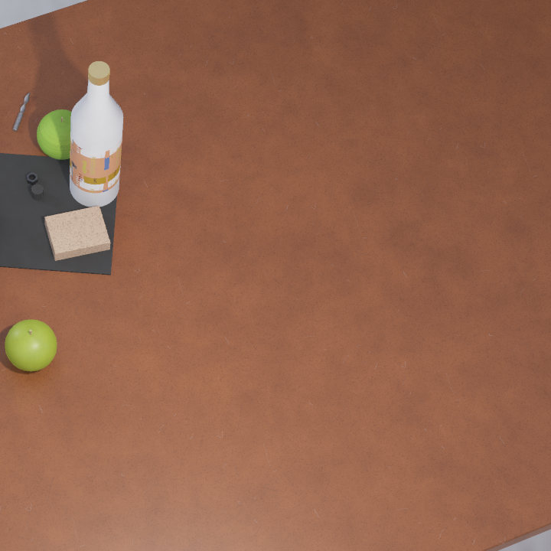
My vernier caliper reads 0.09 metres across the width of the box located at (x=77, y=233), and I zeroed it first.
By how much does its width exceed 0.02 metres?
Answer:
0.07 metres.
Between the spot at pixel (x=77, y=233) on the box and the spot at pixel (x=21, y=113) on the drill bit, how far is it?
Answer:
0.26 metres.
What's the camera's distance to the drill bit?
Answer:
3.09 metres.
